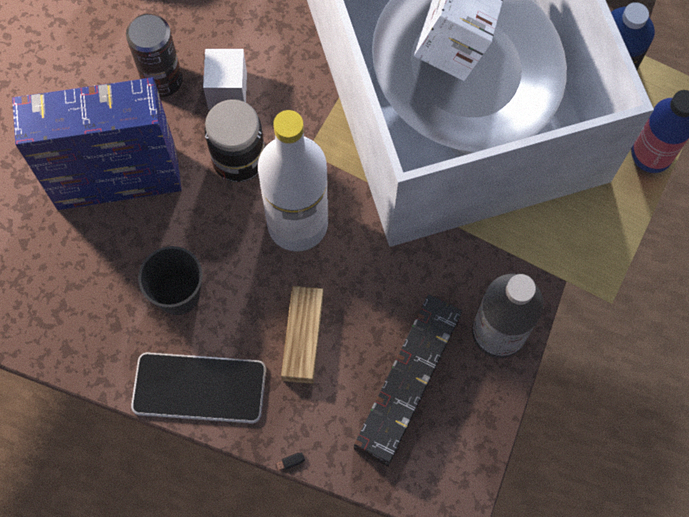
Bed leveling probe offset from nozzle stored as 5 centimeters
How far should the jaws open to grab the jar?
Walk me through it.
Depth ≈ 140.0 cm
Edge pixels: (208, 146), (262, 135)
Span in the image = √((262 − 208)² + (146 − 135)²) = 55 px
Focal length ≈ 1170 px
Actual span = depth × span in the image / focal length = 140.0 × 55 / 1170 = 6.6 cm
